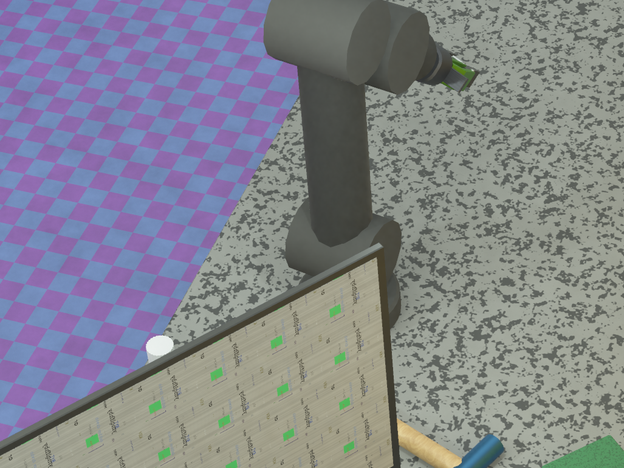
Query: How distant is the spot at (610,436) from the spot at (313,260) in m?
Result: ~0.4 m.
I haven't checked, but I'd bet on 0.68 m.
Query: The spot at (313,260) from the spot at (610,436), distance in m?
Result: ~0.4 m.
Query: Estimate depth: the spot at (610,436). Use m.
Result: ~2.4 m.
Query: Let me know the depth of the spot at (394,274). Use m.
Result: ~2.61 m.
